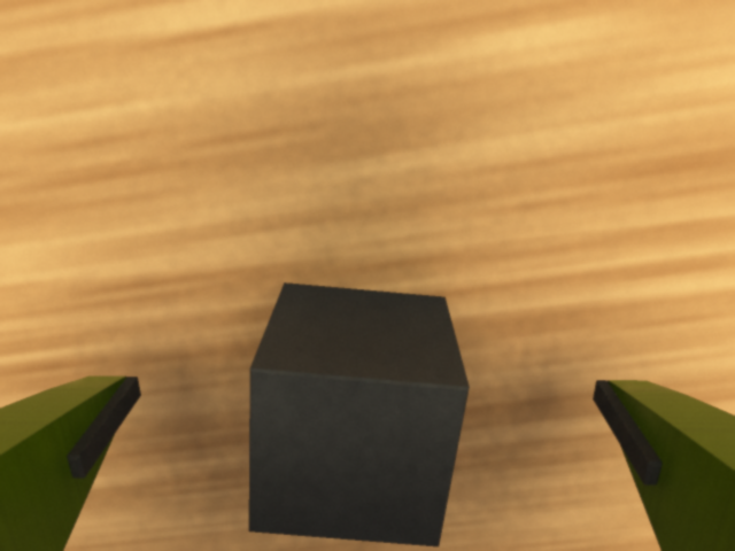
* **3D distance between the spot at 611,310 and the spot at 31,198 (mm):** 123
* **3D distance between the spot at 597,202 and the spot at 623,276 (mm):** 18
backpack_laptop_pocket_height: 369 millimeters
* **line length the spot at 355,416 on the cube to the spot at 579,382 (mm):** 62
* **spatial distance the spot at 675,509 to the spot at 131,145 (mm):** 108
